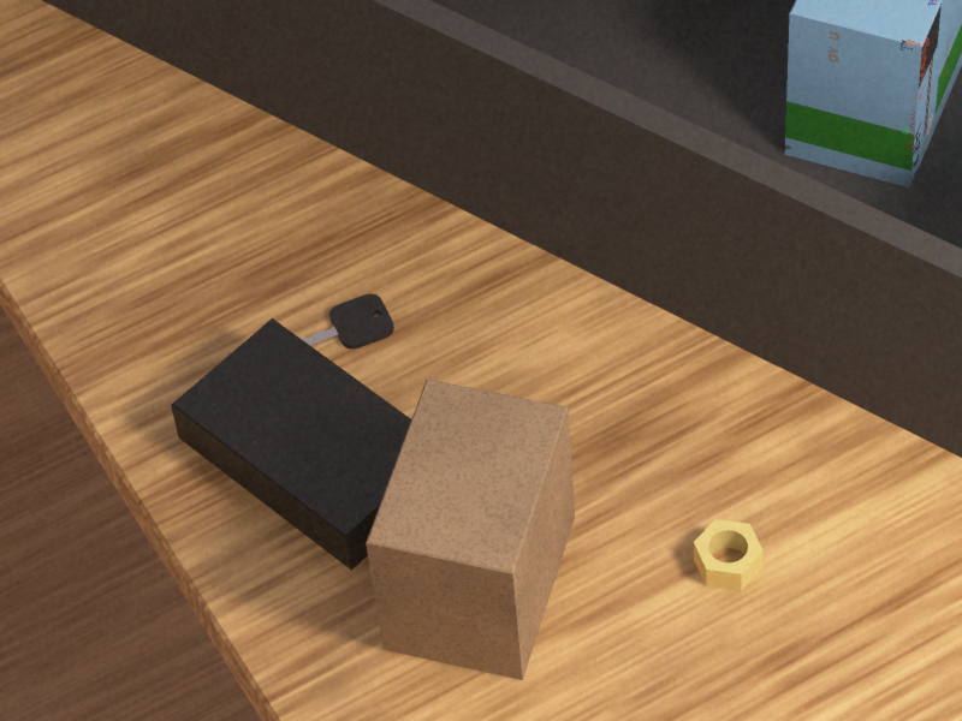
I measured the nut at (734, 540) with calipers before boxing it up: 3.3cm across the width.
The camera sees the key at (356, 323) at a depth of 159.3cm.
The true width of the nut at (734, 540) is 3.3cm.
